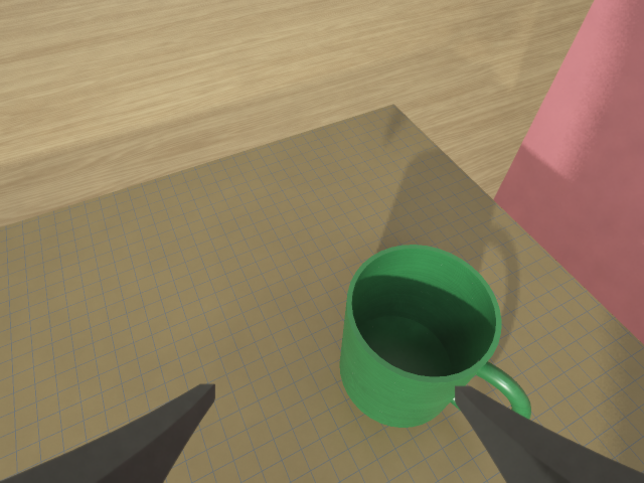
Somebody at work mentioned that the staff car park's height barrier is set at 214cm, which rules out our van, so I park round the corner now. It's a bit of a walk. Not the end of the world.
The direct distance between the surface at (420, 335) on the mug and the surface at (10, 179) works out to 148cm.
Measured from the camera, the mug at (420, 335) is 32cm away.
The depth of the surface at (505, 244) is 38cm.
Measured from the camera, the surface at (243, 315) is 33cm away.
